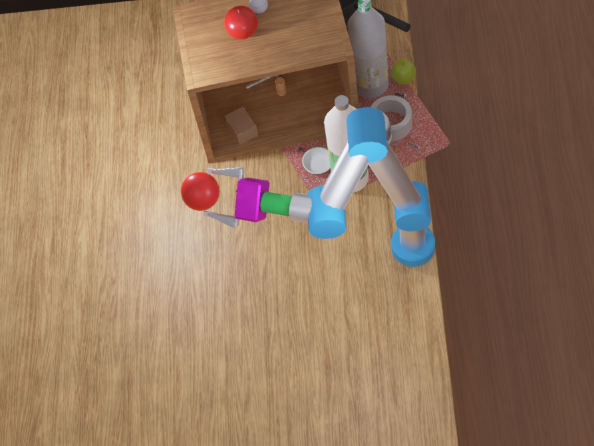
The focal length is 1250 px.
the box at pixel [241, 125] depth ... 3.03 m.
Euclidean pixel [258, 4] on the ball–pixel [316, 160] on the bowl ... 0.41 m.
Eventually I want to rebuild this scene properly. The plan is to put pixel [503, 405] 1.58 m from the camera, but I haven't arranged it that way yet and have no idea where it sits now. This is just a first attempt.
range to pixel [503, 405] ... 3.37 m.
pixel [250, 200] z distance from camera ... 2.58 m.
